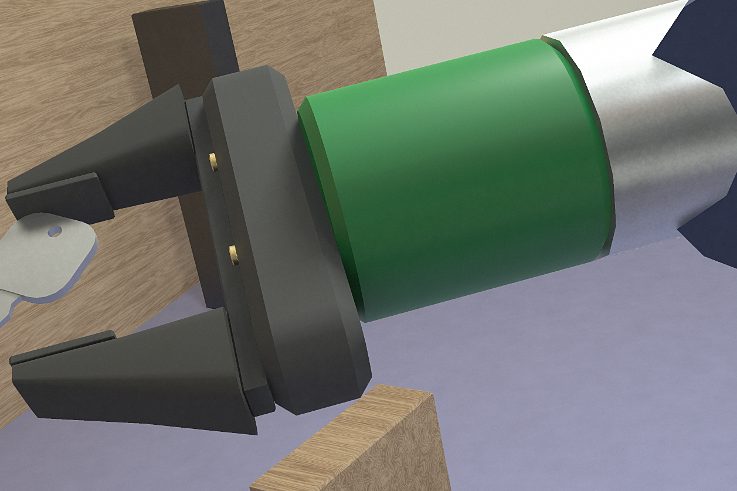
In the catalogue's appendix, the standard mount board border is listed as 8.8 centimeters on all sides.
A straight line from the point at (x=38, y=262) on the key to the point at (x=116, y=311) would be 289 centimeters long.
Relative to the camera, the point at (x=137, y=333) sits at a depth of 24.3 centimeters.
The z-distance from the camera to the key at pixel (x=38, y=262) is 27.2 centimeters.
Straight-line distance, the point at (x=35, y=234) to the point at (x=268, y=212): 7.1 centimeters.
